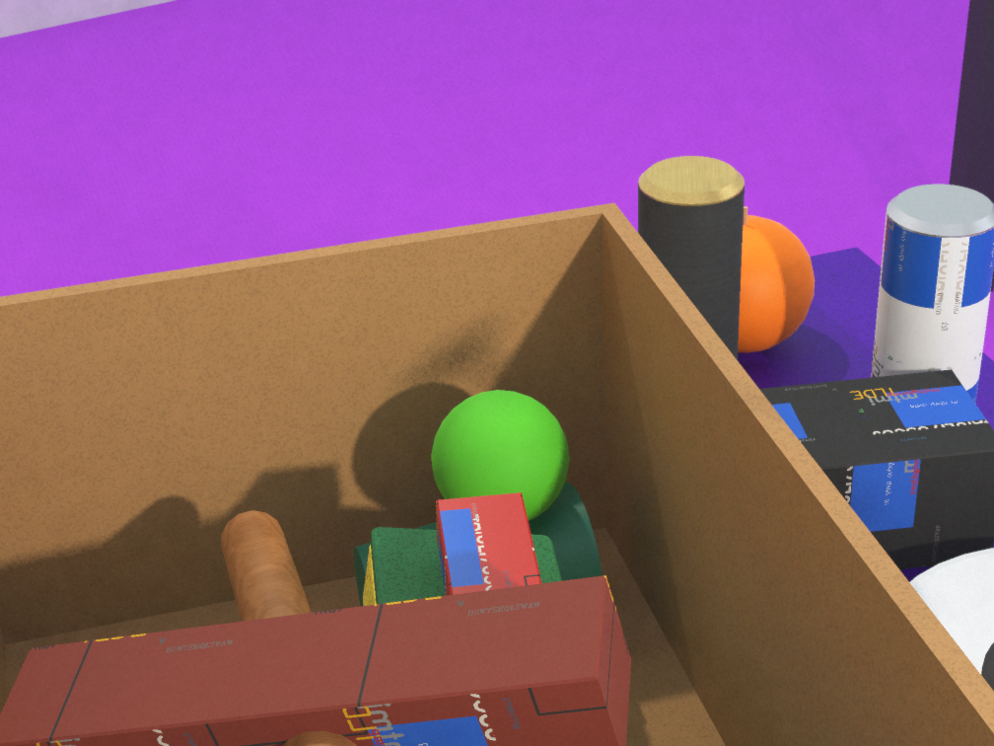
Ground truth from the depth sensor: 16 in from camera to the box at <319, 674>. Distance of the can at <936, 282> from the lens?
That's 24.6 in.
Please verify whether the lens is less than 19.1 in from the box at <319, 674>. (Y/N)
Y.
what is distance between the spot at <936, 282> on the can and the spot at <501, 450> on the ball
Straight line: 7.9 in.
